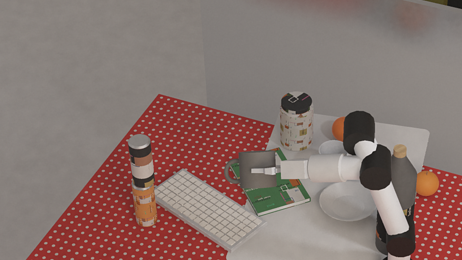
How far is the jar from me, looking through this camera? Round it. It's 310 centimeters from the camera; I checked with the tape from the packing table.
The camera sees the jar at a depth of 310 centimeters.

